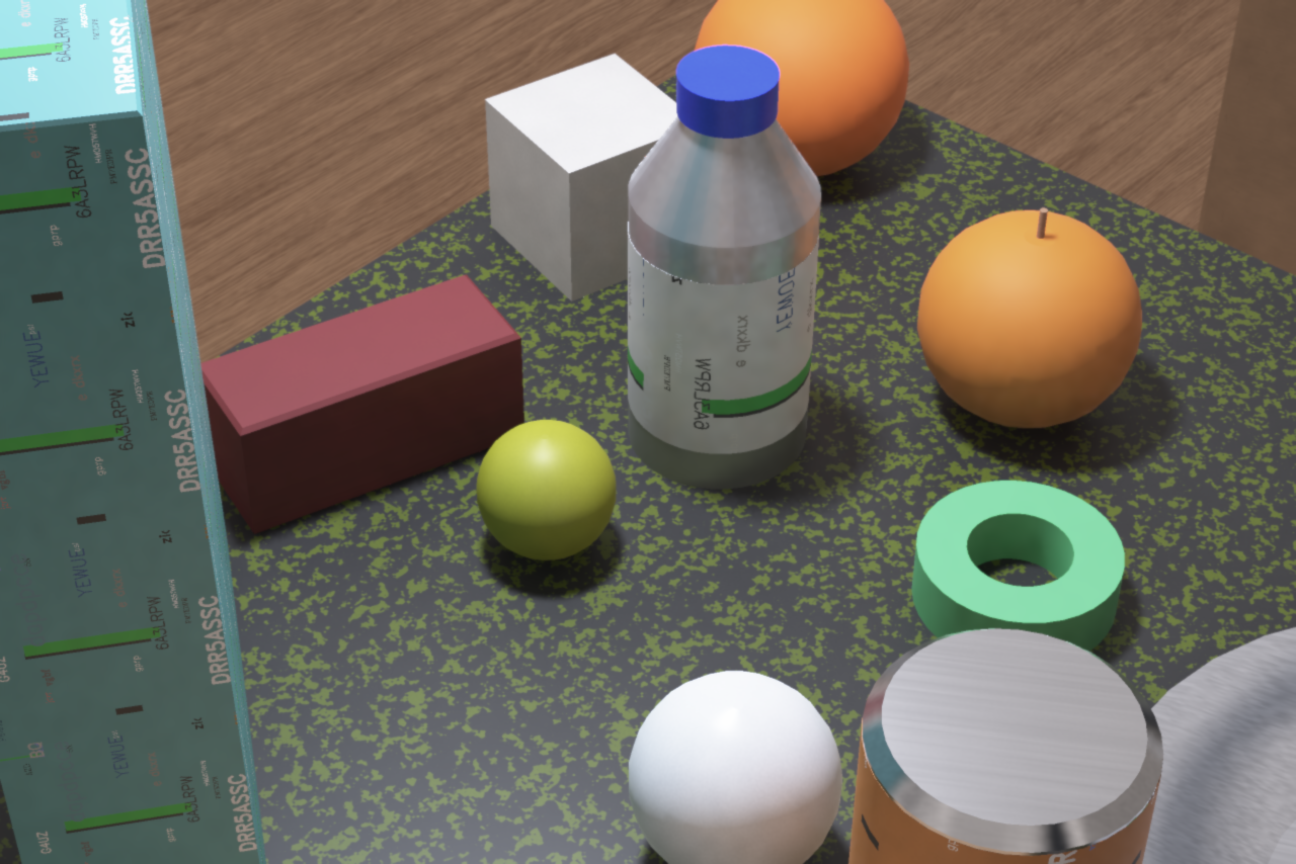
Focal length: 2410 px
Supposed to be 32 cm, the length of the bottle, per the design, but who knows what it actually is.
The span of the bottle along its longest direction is 14.3 cm.
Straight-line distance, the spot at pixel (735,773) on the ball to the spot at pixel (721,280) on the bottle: 16.7 cm.
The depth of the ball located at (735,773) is 61 cm.
